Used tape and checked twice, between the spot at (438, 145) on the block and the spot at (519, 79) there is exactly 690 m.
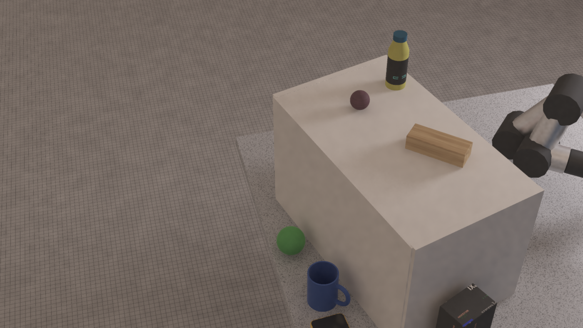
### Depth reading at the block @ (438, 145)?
About 1.56 m

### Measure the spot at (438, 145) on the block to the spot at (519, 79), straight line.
I think there's been a mix-up: it looks like 2.21 m, not 690 m.

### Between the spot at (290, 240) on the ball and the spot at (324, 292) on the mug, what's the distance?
About 0.17 m

